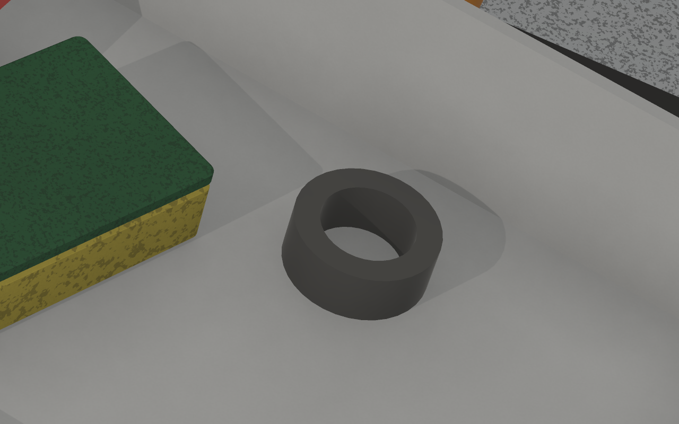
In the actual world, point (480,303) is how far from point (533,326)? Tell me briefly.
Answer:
19 millimetres or so.
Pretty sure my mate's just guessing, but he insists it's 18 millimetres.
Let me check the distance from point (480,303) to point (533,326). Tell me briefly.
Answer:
roughly 19 millimetres
